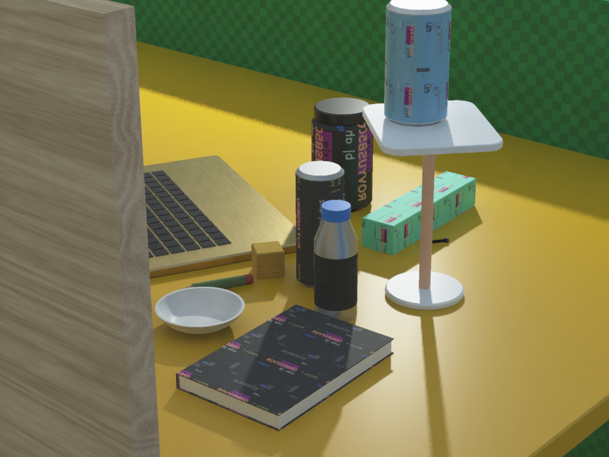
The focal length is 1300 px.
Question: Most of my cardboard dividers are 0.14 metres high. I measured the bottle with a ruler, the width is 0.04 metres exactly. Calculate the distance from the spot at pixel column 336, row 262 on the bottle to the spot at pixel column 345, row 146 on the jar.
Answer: Straight line: 0.27 metres.

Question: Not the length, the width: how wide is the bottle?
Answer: 0.04 metres

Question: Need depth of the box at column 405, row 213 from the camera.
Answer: The camera is 1.37 metres from the box at column 405, row 213.

